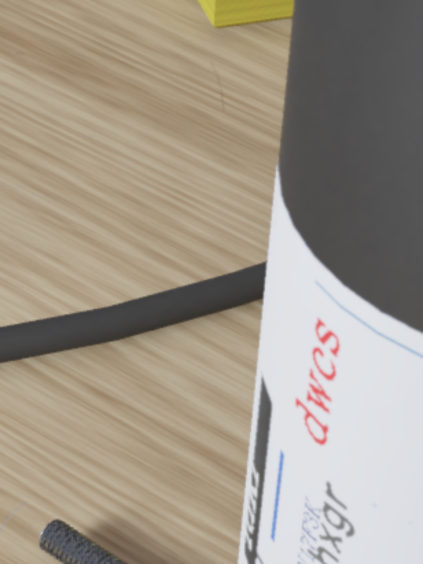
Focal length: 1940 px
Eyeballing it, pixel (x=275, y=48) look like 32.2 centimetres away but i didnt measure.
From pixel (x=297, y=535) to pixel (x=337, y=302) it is 3.6 centimetres.
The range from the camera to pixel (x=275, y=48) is 43.7 centimetres.
